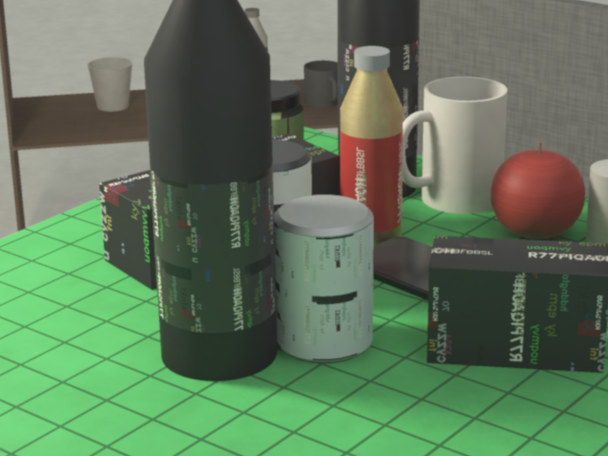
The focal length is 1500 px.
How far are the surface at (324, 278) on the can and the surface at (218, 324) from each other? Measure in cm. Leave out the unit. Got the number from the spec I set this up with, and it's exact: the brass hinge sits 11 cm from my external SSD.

8.3

